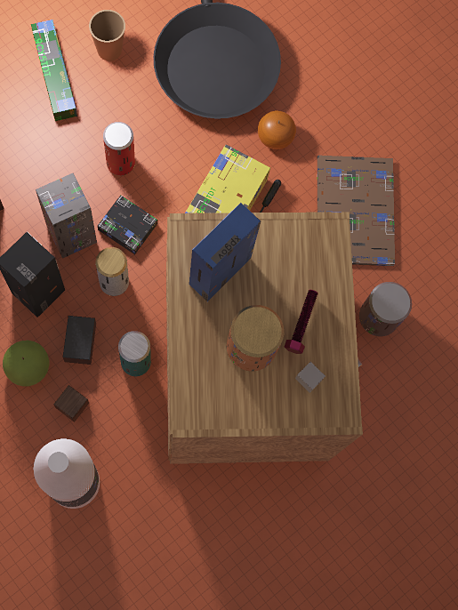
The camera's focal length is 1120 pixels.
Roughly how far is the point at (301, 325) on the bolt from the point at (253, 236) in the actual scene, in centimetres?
16

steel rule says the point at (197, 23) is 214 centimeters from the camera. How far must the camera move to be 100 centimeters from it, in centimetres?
114

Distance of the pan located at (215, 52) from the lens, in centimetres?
214

